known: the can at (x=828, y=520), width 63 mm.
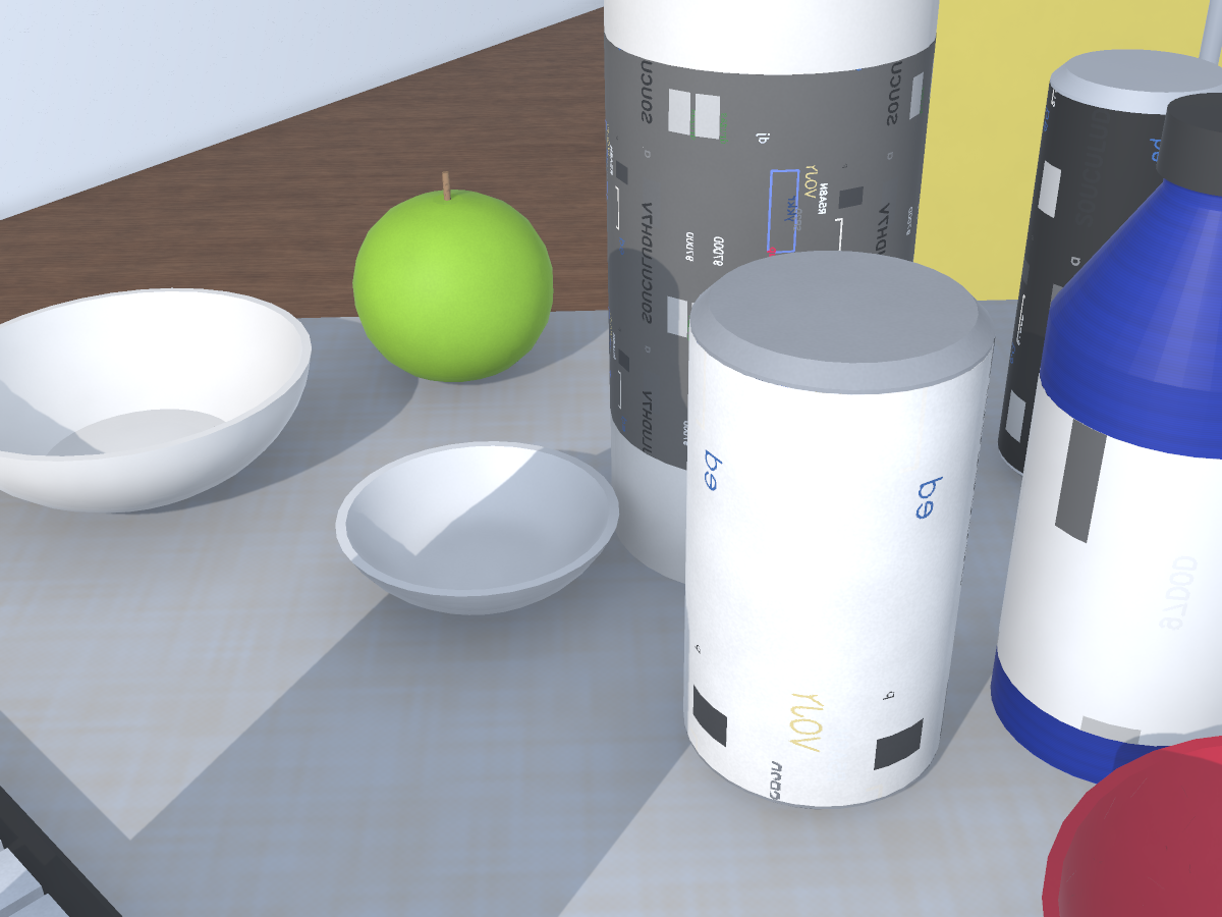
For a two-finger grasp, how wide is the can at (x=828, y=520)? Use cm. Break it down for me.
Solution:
True size = 6.3 cm (given)
Answer: 6.3 cm
